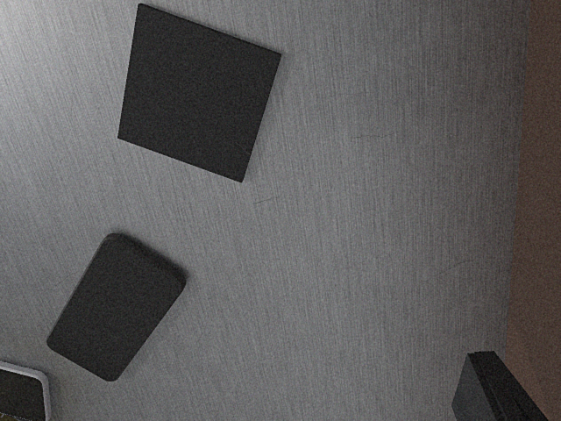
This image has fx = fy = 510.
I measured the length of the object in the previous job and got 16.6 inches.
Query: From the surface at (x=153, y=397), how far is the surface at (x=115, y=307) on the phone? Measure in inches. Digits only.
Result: 4.4
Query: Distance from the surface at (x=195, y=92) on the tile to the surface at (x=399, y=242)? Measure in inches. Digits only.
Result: 6.7
